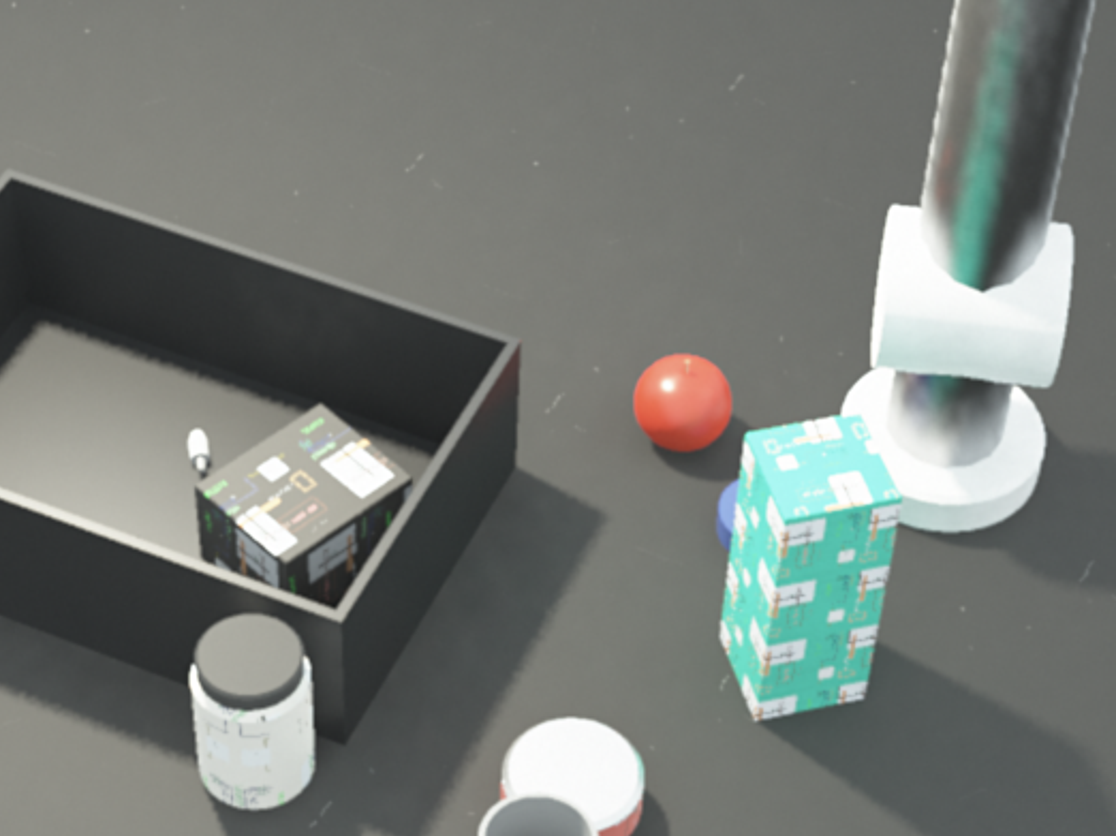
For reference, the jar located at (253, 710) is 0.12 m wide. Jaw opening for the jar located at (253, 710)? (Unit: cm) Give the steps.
Real size = 12.0 cm (from the question)
There's nothing to calculate: the width is 12.0 cm.
